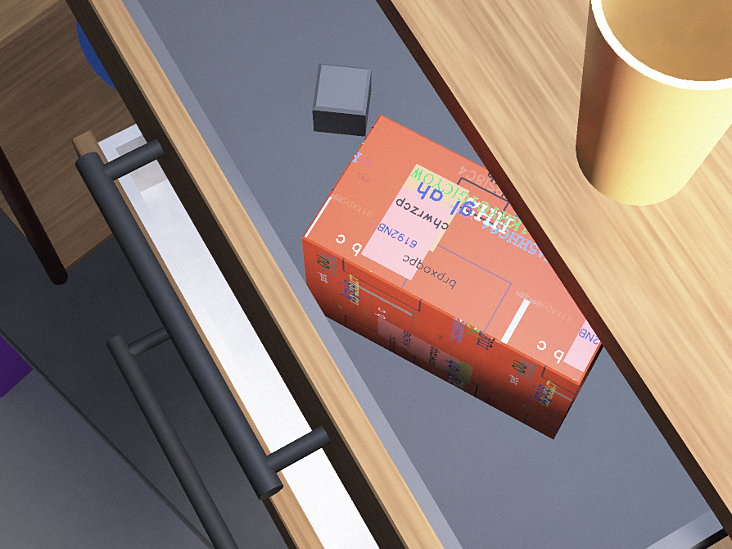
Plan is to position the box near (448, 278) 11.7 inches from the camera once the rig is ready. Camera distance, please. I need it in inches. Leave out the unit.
22.1
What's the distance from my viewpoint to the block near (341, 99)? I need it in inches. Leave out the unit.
25.7
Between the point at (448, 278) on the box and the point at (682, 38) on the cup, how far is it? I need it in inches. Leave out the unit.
4.9
